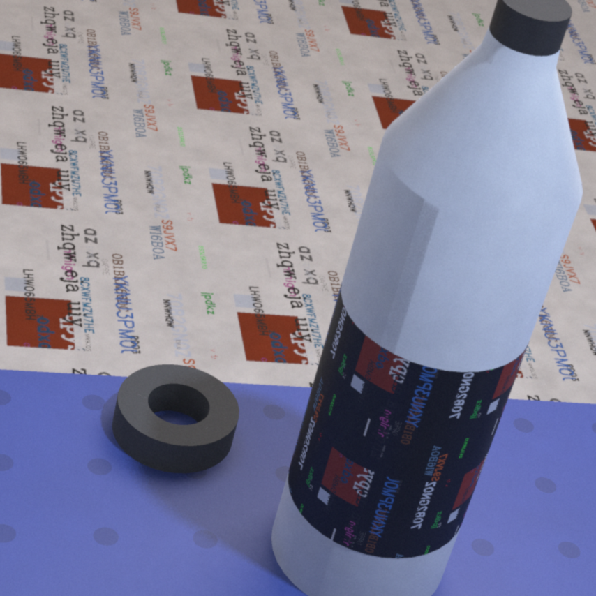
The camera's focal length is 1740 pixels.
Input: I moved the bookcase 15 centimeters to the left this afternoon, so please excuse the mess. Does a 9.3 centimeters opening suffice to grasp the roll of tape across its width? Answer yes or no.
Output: yes
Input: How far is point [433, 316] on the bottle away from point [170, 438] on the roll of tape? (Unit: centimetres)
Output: 20.2 centimeters
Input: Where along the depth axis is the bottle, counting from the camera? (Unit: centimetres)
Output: 73.1 centimeters
